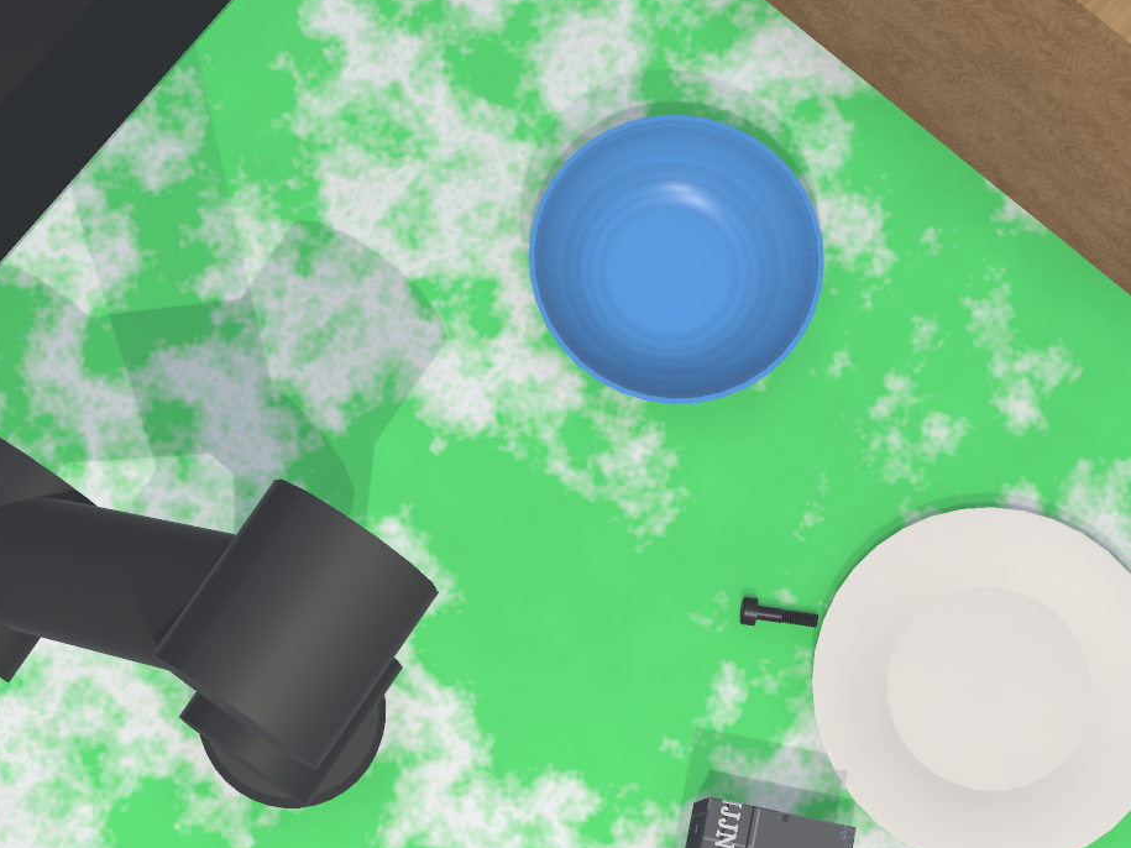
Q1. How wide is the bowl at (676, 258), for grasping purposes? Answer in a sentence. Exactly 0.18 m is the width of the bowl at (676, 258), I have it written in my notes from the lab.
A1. For the bowl at (676, 258), the width is 0.18 m.

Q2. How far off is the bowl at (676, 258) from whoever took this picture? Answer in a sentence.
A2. The depth of the bowl at (676, 258) is 2.12 m.

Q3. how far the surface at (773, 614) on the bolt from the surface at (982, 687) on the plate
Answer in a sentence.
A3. The vector from the surface at (773, 614) on the bolt to the surface at (982, 687) on the plate has a length of 0.14 m.

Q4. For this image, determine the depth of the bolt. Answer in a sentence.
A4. The range from the camera to the bolt is 2.08 m.

